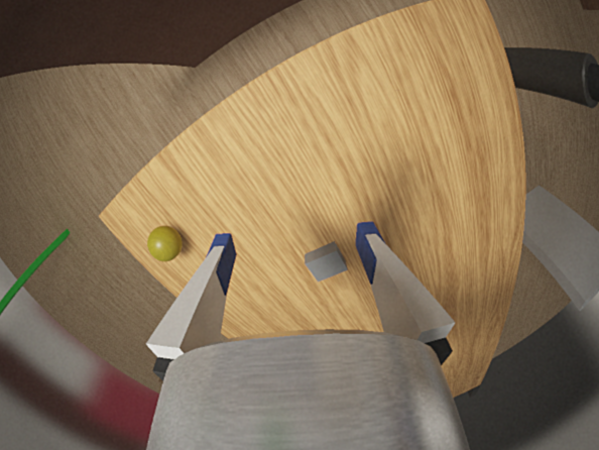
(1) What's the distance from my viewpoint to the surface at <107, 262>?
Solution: 145.7 cm.
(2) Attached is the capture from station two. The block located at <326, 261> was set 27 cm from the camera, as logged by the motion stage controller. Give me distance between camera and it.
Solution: 27 cm.
